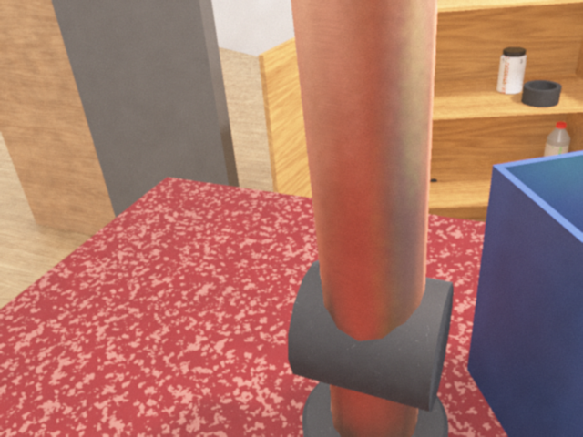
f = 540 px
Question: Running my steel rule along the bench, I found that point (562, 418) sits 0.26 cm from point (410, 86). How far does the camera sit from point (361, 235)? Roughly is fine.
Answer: ~0.31 m

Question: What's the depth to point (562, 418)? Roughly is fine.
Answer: ~0.37 m

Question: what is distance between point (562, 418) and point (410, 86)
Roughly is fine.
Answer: That 0.26 cm doesn't fit this picture. I'd estimate 0.26 m.

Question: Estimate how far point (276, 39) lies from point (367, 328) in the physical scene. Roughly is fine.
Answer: ~4.2 m

